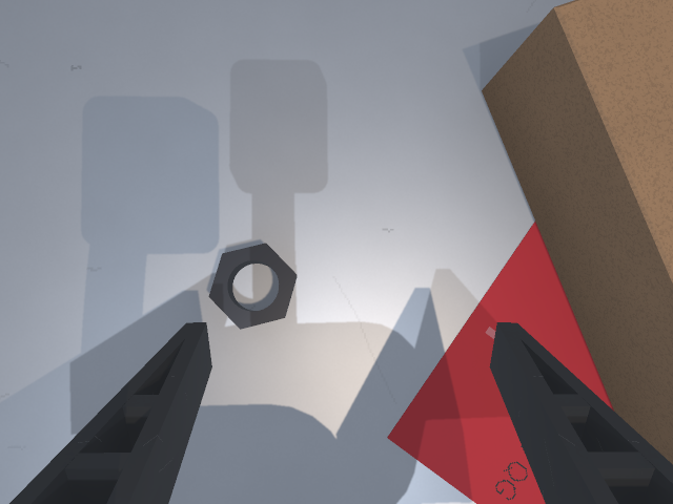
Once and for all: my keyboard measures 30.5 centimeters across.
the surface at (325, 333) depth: 18.1 centimeters
